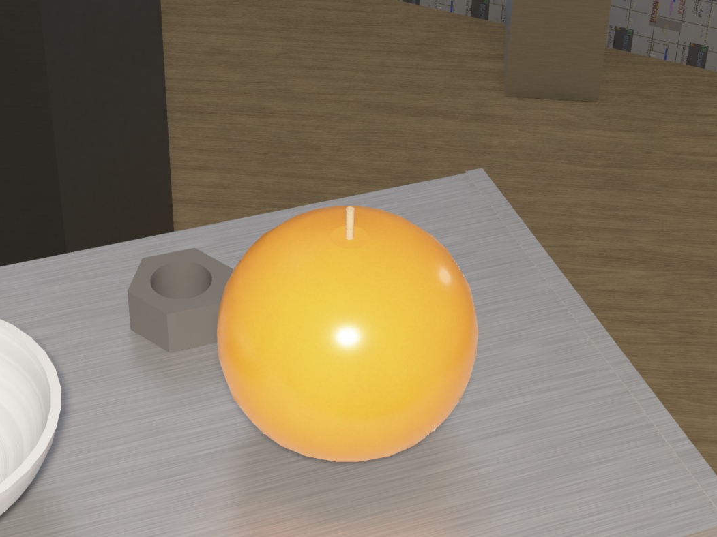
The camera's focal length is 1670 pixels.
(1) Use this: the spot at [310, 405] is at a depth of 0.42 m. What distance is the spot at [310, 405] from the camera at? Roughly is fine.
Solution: 0.42 m.
